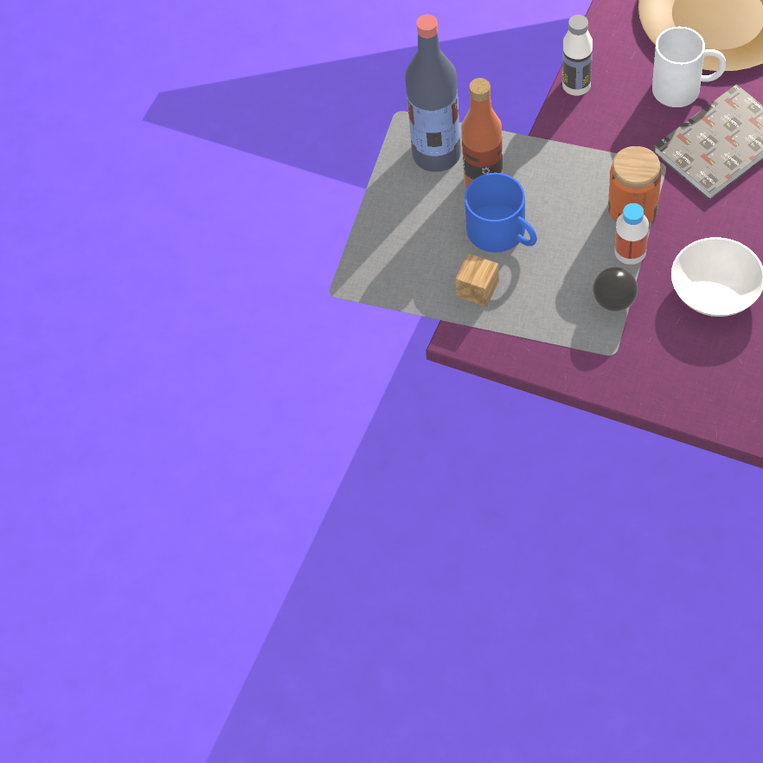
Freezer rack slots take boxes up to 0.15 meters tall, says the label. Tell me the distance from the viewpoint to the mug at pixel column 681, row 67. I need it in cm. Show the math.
Physical size ≈ 11.1 cm
Edges: (652, 92), (703, 41)
Apparent size = √((703 − 652)² + (92 − 41)²) = 72 px
Focal length ≈ 1860 px
Distance from the camera = focal length × physical size ÷ apparent size = 1860 × 11.1 ÷ 72 = 286.8 cm
